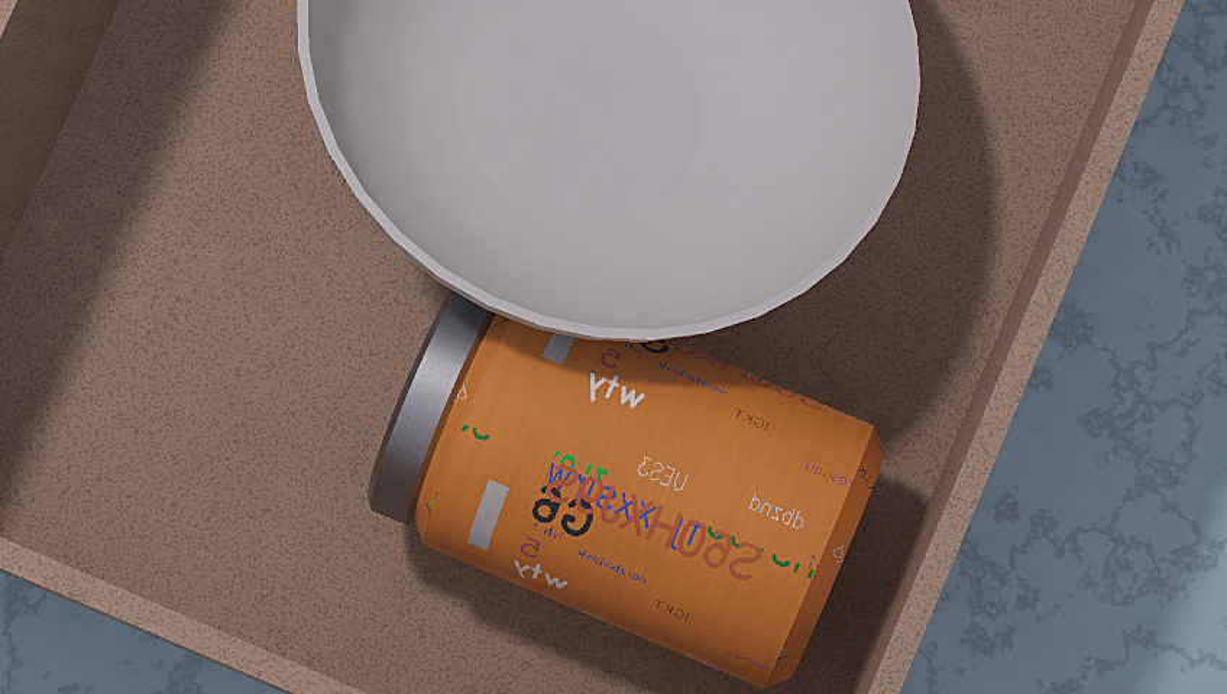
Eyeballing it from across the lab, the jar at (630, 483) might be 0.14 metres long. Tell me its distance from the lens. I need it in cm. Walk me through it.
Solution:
Physical span ≈ 13.1 cm
Edges: (406, 383), (839, 566)
Span in the image = √((839 - 406)² + (566 - 383)²) = 470 px
Focal length ≈ 3690 px
Depth = focal length × physical span / span in the image = 3690 × 13.1 / 470 = 102.8 cm
